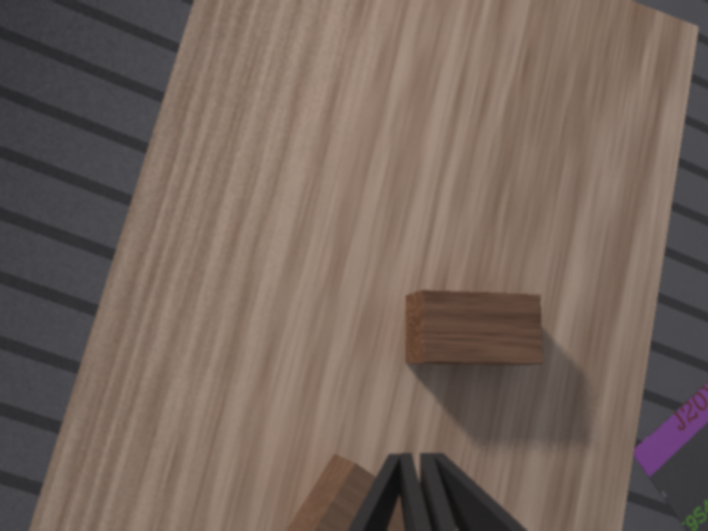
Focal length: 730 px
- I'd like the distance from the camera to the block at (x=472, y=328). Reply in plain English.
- Roughly 307 millimetres from the viewpoint.
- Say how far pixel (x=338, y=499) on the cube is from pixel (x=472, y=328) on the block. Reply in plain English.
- Just about 89 millimetres.
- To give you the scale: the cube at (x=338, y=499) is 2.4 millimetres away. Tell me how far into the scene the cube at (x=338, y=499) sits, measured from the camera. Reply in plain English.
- That 2.4 millimetres doesn't fit this picture. I'd estimate 270 millimetres.
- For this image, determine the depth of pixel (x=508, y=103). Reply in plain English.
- 353 millimetres.
